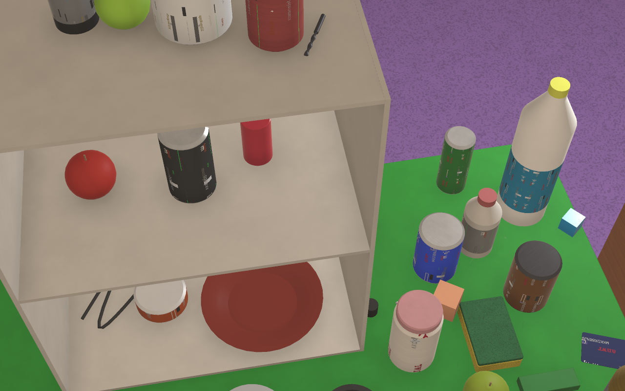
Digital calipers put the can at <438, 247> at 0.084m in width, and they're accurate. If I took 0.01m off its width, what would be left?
0.074m
